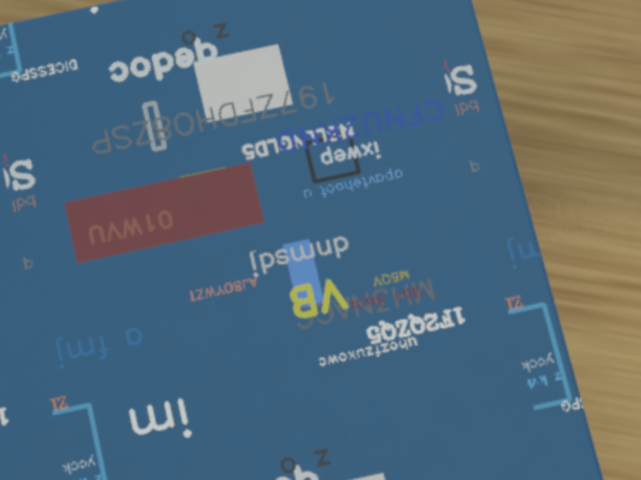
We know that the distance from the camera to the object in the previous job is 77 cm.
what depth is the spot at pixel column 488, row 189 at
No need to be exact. It's 40 cm away.
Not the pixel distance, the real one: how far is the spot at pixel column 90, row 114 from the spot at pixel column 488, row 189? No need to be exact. About 8 cm, straight-line.
